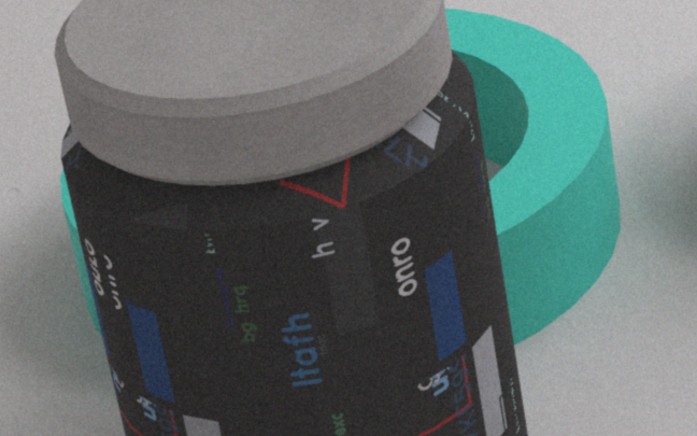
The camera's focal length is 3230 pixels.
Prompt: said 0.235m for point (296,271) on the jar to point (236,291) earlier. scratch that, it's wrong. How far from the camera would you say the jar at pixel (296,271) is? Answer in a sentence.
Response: Measured from the camera, the jar at pixel (296,271) is 0.485m away.

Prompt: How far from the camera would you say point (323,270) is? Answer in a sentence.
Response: In camera coordinates, point (323,270) has a depth of 0.486m.

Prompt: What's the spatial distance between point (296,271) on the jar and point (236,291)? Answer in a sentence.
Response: As the crow flies, point (296,271) on the jar to point (236,291) is 0.01m.

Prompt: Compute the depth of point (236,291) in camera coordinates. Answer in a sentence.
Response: The distance between the lens and point (236,291) is 0.487m.

